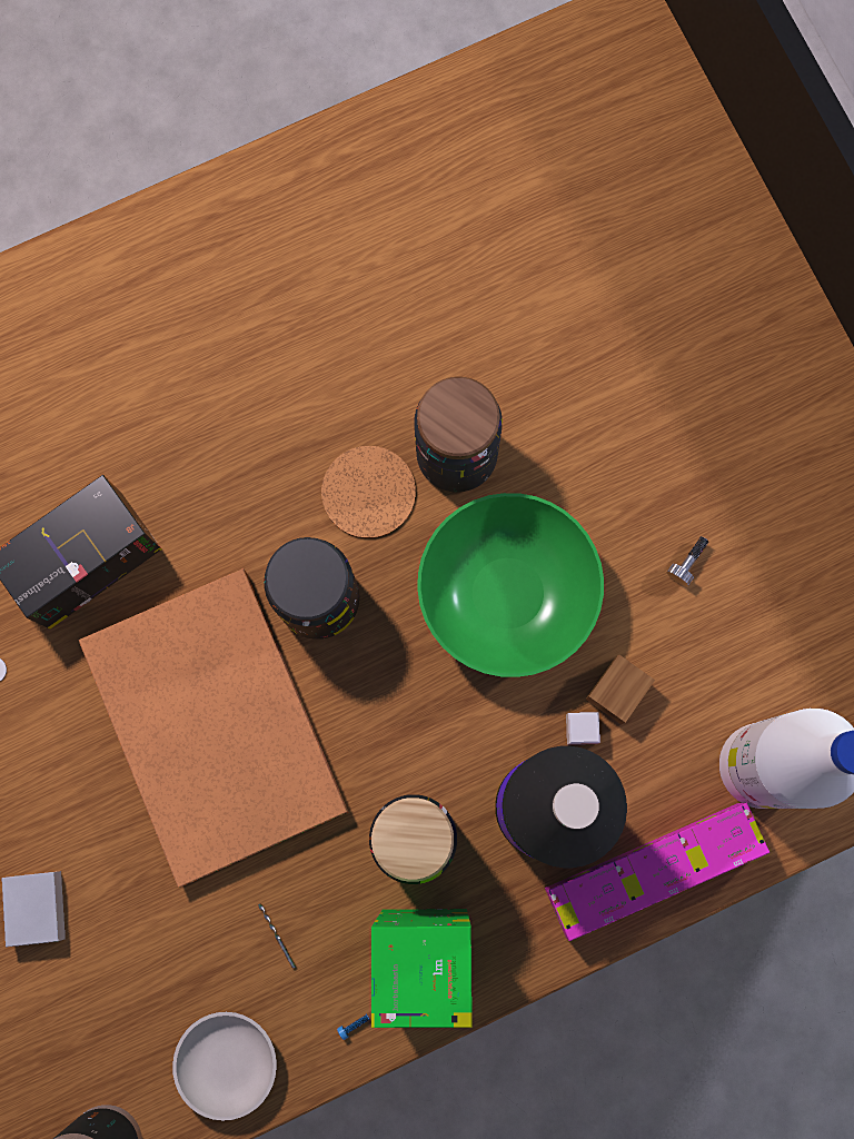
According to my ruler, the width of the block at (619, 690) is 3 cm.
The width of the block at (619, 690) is 3 cm.
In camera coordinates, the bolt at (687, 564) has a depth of 97 cm.
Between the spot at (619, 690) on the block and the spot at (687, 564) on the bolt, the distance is 10 cm.
